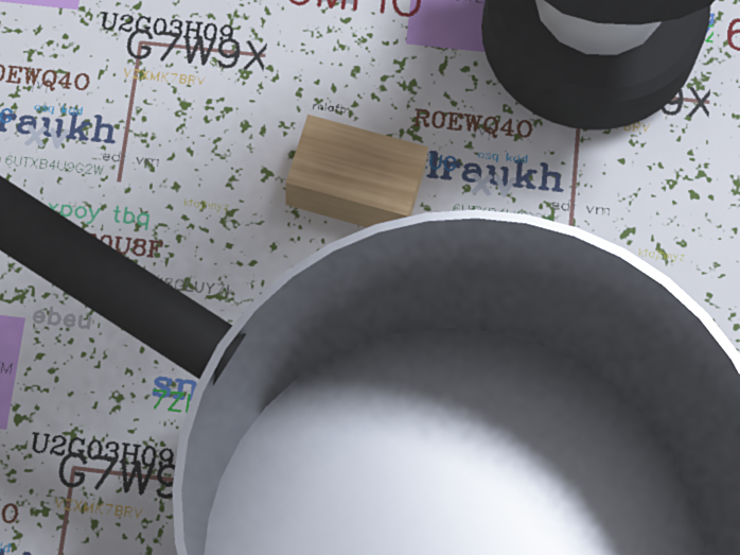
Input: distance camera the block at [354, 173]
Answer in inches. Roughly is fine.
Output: 33 in
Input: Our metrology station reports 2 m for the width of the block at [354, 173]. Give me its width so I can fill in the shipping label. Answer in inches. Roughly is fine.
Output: About 2 in, going by the photo. Is 2 m a typo?
